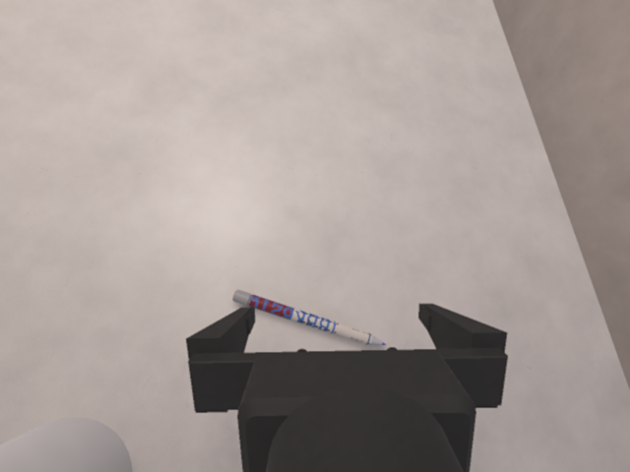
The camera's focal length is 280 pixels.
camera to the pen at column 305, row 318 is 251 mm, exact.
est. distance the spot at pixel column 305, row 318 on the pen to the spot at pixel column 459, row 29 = 459 mm
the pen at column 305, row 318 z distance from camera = 251 mm
